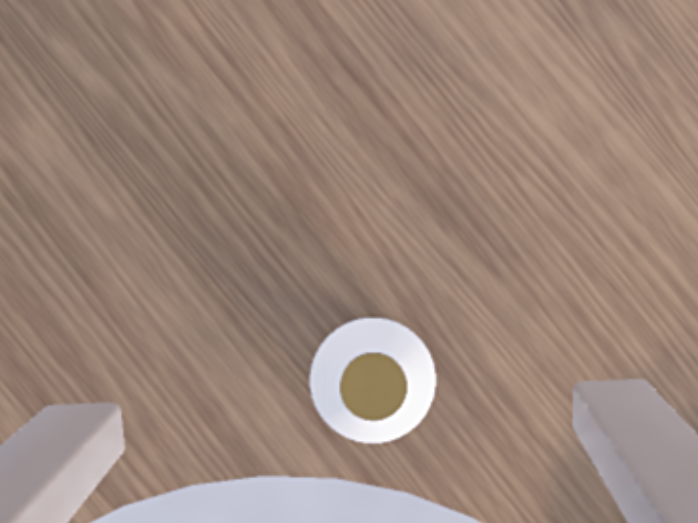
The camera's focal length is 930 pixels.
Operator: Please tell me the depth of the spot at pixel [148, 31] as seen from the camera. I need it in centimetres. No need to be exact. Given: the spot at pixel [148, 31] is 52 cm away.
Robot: 52 cm
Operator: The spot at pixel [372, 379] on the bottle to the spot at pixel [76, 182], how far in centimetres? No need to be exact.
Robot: 23 cm
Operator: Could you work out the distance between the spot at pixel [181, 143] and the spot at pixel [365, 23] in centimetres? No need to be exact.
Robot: 12 cm
